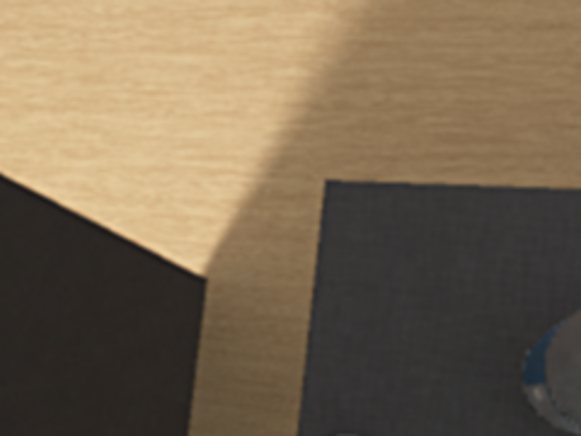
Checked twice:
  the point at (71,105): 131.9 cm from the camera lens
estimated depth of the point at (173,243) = 120.2 cm
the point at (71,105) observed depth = 131.9 cm
